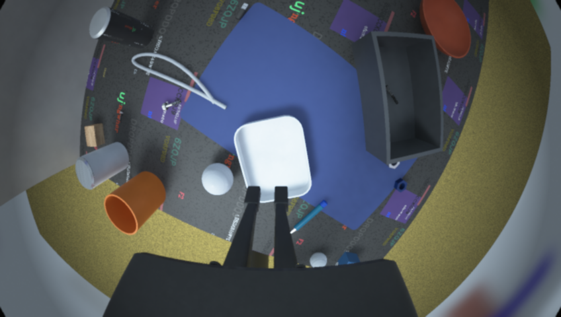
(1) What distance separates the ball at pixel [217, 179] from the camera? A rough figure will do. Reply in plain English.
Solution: 31 centimeters or so.
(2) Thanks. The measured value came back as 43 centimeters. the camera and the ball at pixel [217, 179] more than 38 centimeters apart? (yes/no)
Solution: yes
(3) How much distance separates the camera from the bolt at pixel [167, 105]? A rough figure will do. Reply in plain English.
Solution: The depth is 43 centimeters.
